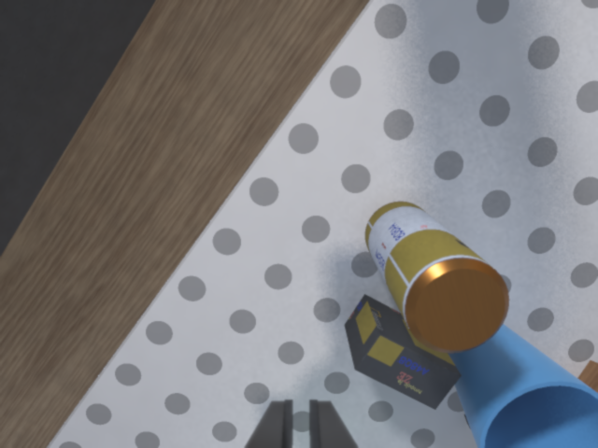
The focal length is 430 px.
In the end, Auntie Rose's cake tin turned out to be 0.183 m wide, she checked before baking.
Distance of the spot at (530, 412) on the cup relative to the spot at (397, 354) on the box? Roughly 0.125 m.
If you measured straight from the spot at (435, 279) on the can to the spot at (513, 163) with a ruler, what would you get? Estimated: 0.171 m.
